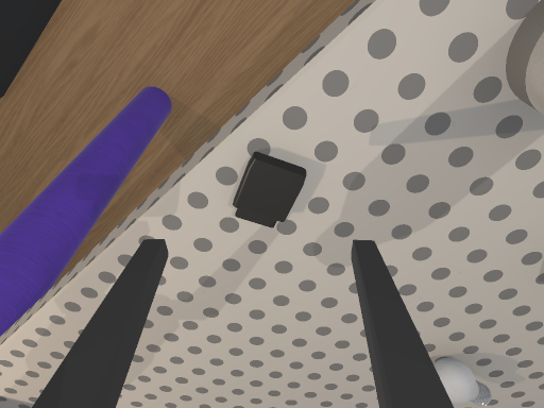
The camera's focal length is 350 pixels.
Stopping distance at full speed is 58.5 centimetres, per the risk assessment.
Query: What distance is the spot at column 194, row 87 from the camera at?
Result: 90.6 centimetres
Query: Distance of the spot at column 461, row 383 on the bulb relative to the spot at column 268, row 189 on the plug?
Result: 20.9 centimetres
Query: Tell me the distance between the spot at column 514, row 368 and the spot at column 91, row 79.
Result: 101.2 centimetres
